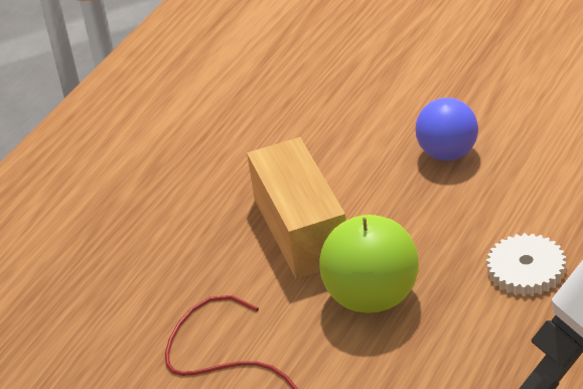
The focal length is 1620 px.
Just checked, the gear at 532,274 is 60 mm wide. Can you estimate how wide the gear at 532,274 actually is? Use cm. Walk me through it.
Real span ≈ 6.0 cm (given)
There's nothing to calculate: the width is 6.0 cm.
